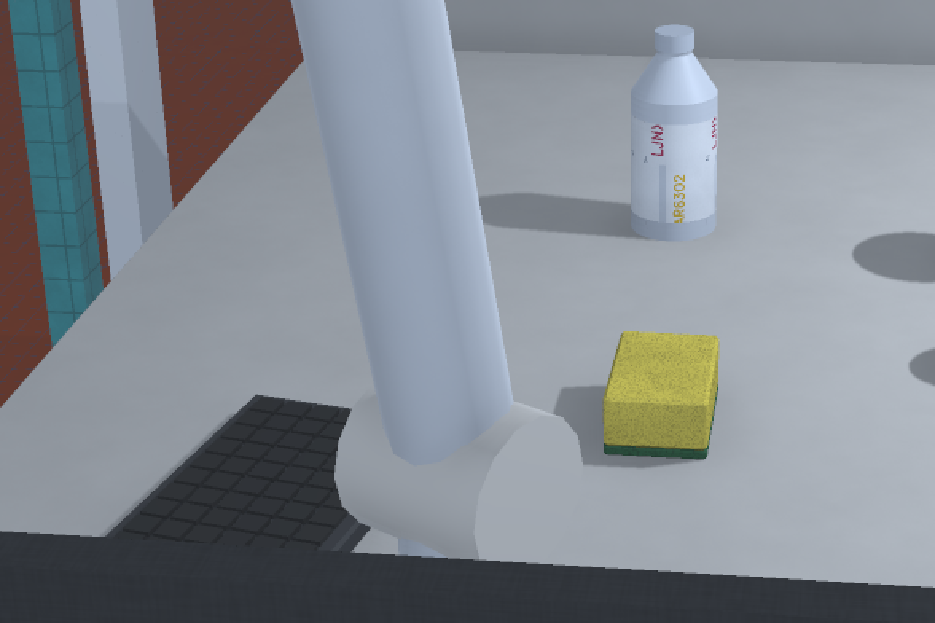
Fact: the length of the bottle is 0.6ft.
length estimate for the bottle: 0.6ft
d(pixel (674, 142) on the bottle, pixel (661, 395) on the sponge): 1.3ft
